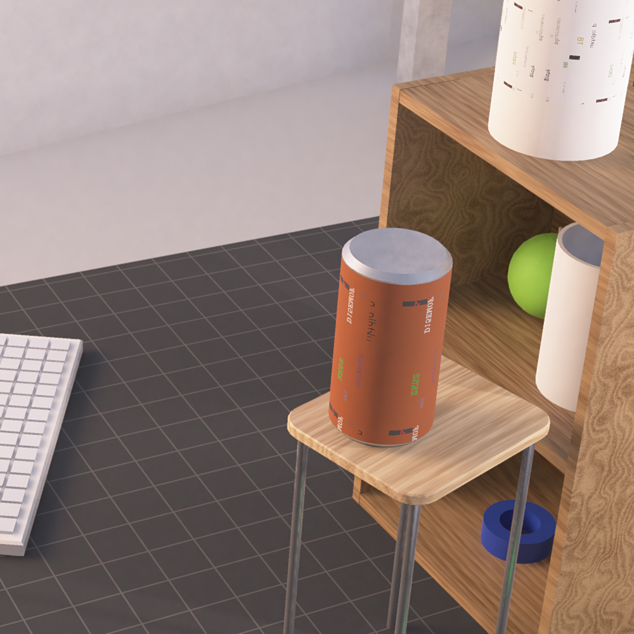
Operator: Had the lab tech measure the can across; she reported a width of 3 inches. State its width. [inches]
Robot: 3 inches
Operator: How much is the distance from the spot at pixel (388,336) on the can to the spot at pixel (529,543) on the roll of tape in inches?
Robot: Approximately 17.1 inches
